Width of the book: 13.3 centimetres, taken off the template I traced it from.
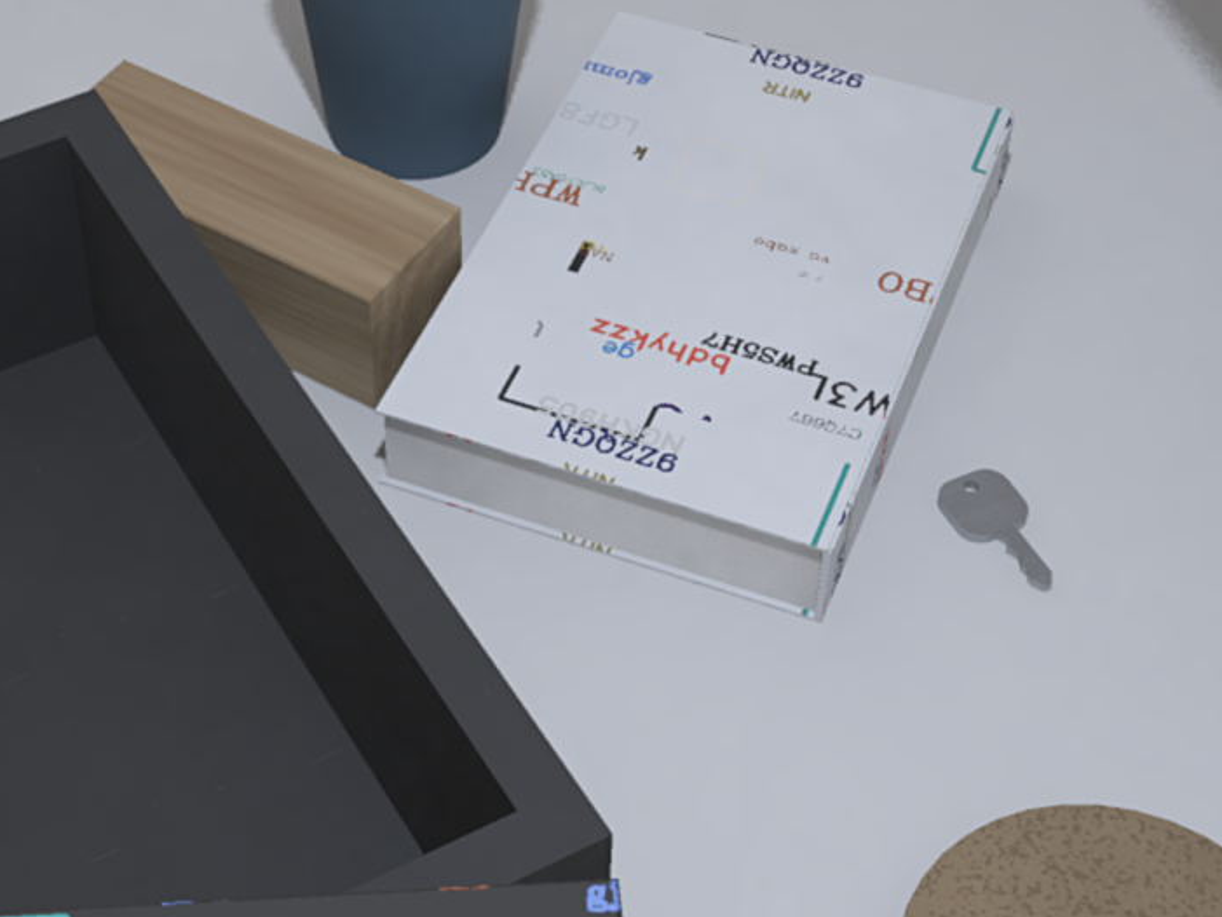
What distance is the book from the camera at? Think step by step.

Actual size ≈ 13.3 cm (from the question)
Endpoints: (495, 214), (918, 388)
Apparent size = √((918 - 495)² + (388 - 214)²) = 457 px
Focal length ≈ 2570 px
Distance = focal length · actual size / apparent size = 2570 · 13.3 / 457 = 74.8 cm
